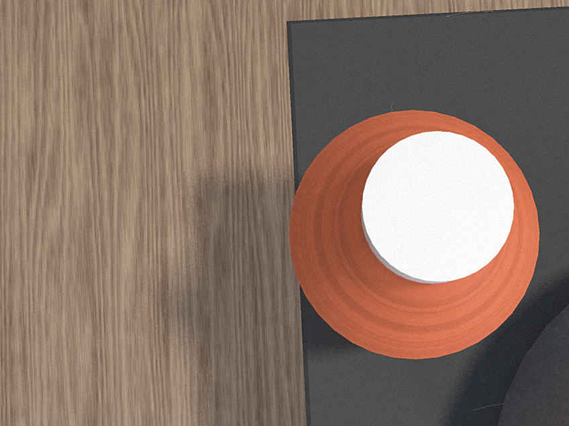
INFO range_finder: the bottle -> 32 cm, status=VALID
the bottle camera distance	32 cm
